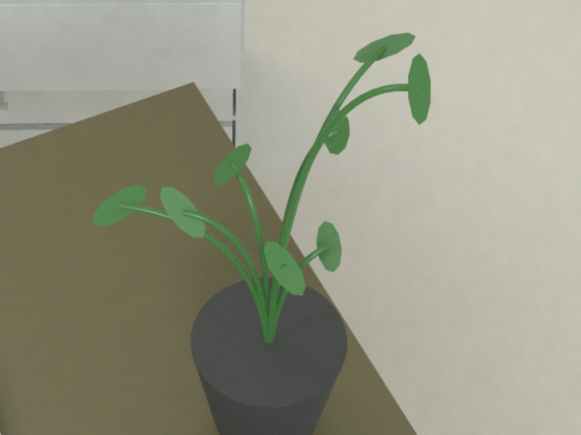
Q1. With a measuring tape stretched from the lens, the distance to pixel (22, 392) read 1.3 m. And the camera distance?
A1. 1.3 m

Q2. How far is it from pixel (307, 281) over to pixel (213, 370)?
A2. 0.198 m

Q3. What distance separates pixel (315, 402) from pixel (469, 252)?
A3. 1.534 m

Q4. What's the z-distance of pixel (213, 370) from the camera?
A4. 1.198 m

